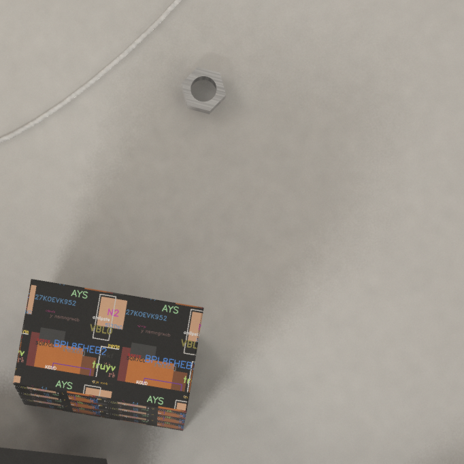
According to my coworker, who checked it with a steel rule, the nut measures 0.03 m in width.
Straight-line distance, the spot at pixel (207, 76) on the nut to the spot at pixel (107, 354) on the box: 0.26 m.
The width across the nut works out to 0.03 m.
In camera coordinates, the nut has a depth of 2.08 m.
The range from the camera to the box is 1.89 m.
